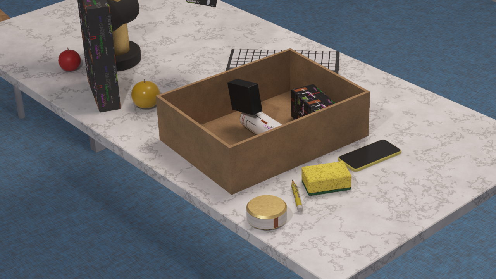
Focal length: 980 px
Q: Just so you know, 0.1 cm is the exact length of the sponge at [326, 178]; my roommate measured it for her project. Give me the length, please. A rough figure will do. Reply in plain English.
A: It looks closer to 0.1 metres, so I'd double-check that 0.1 cm.
